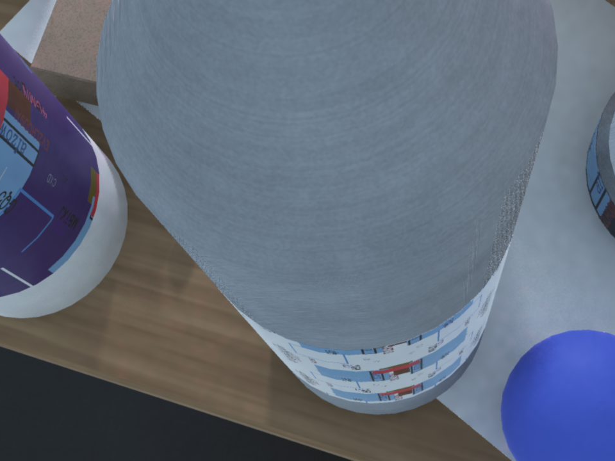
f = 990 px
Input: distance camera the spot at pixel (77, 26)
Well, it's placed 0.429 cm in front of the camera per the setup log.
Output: About 0.429 meters, going by the photo. Is 0.429 cm a typo?
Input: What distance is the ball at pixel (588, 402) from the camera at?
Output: 0.331 meters
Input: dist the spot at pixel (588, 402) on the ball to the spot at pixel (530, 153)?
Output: 0.177 meters
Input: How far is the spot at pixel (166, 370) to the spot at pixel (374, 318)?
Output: 0.217 meters
